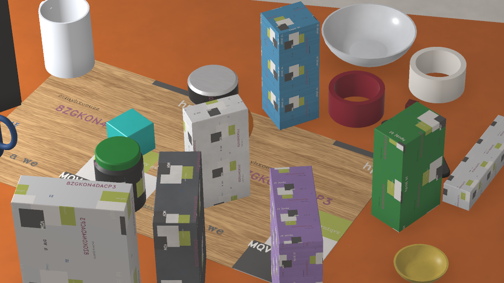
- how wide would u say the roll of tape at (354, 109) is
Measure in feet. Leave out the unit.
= 0.3
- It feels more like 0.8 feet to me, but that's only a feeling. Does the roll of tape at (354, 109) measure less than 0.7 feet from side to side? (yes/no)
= Yes.
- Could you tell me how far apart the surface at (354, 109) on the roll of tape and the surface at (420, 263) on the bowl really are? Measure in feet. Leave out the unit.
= 1.1
